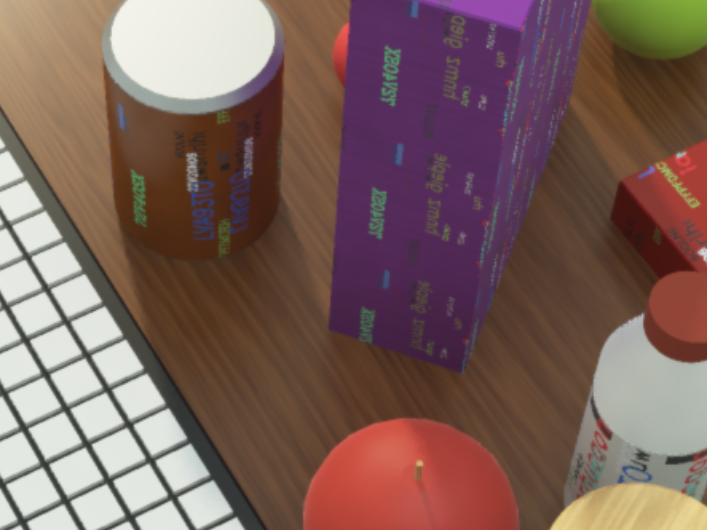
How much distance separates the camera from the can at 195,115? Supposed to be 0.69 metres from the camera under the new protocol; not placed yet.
Around 0.818 metres
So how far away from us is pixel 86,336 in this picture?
Around 0.86 metres
